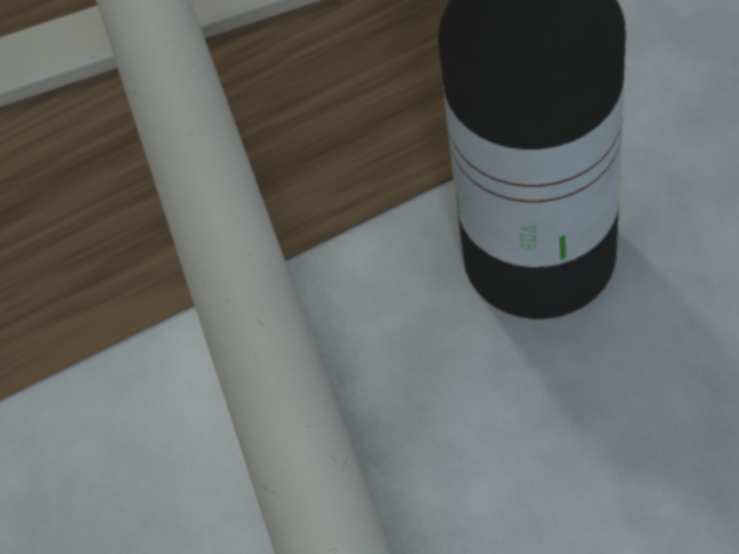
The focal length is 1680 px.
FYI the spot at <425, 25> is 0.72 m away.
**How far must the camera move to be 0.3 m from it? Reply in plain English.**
Going by the figure you gave, it's 0.42 m.

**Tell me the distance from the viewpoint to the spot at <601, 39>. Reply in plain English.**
The camera is 0.522 m from the spot at <601, 39>.

